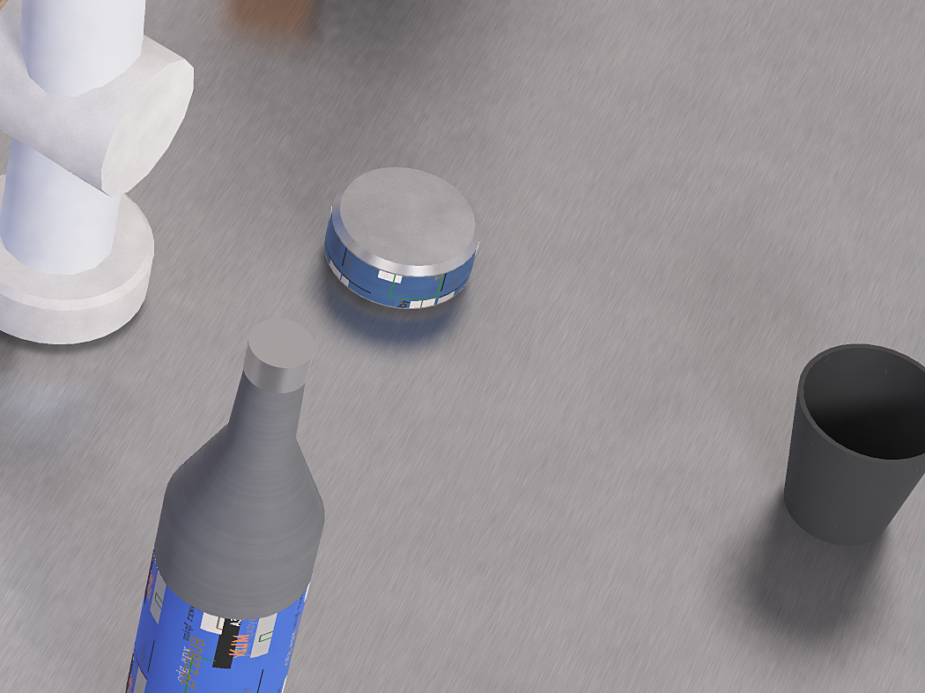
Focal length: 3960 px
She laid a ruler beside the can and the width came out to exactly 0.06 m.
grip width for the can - 0.06 m
